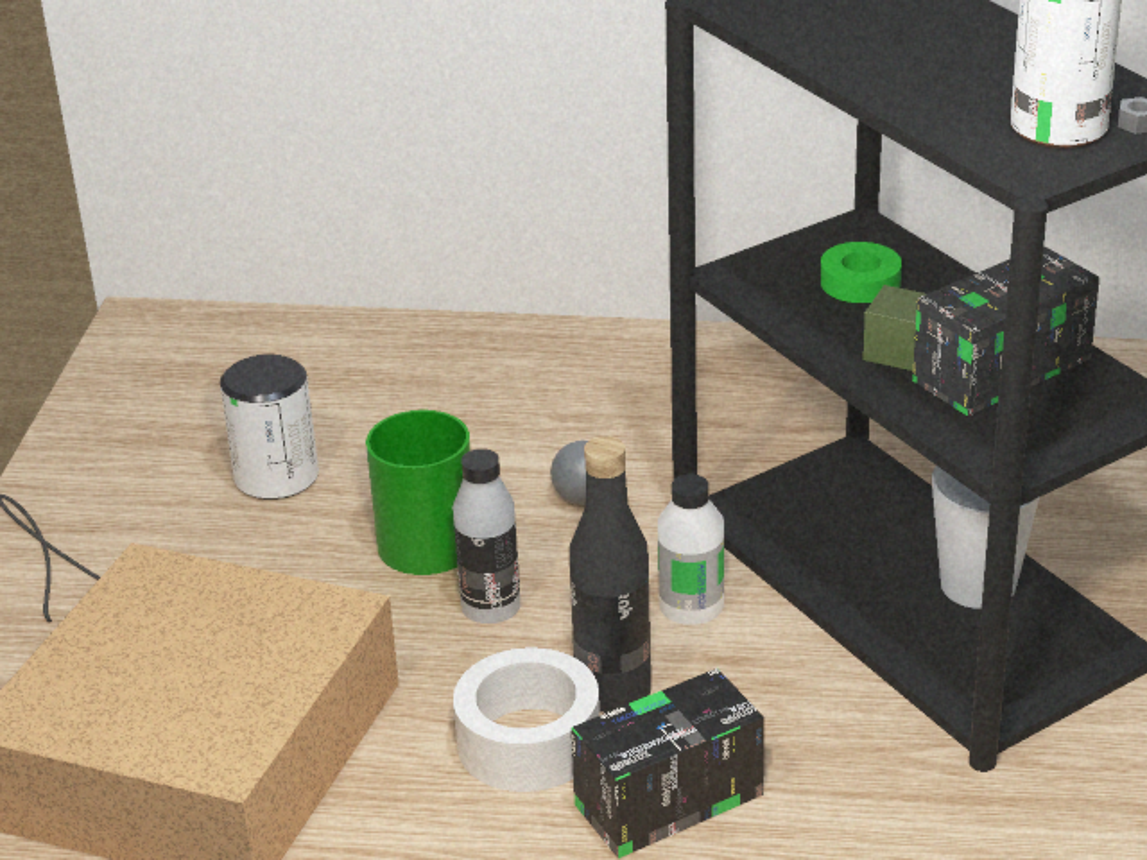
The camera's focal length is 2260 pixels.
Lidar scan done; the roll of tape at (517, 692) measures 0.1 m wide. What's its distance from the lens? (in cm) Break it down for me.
True size = 10.0 cm (your figure)
Endpoints: (456, 720), (585, 720)
Size in the image = 585 - 456 = 129 px
Depth = focal length * true size / size in the image = 2260 * 10.0 / 129 = 175.2 cm
